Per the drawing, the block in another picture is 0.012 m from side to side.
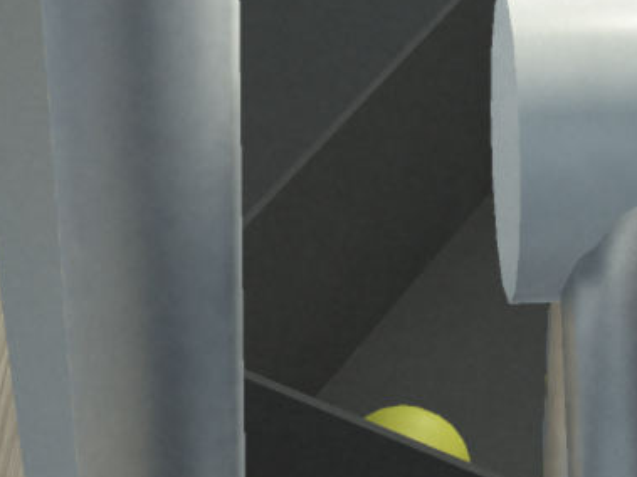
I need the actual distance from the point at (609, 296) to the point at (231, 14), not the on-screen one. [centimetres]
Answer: About 13.8cm.
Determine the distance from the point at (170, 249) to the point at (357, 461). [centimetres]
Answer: About 39.8cm.
